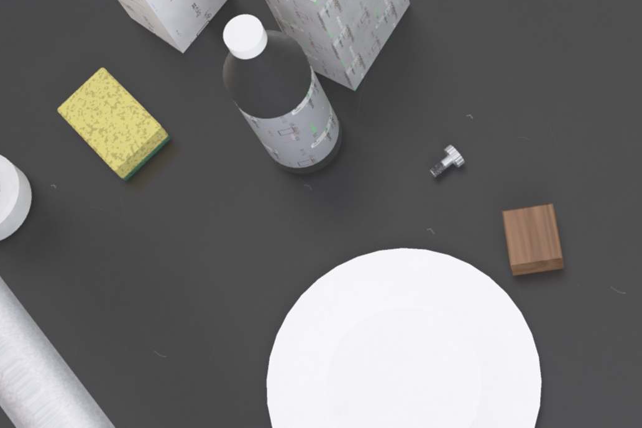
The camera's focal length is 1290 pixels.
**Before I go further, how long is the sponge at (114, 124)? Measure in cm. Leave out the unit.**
9.2

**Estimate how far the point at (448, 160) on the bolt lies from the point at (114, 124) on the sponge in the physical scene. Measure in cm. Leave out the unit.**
29.8

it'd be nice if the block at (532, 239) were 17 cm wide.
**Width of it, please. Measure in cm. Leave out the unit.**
4

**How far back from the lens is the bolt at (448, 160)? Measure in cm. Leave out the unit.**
107.6

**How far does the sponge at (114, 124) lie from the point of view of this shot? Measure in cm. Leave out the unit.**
114.8

